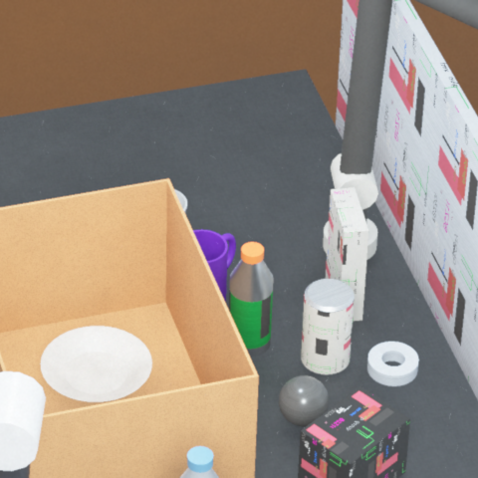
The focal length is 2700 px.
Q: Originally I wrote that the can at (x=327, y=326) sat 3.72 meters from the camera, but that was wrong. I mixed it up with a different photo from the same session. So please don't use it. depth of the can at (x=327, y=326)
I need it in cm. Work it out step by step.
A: True size: about 13.3 cm
Opposite edges: (323, 374), (330, 278)
Size in the image = sqrt((330 - 323)^2 + (374 - 278)^2) = 96 px
Distance = focal length * true size / size in the image = 2700 * 13.3 / 96 = 374.1 cm
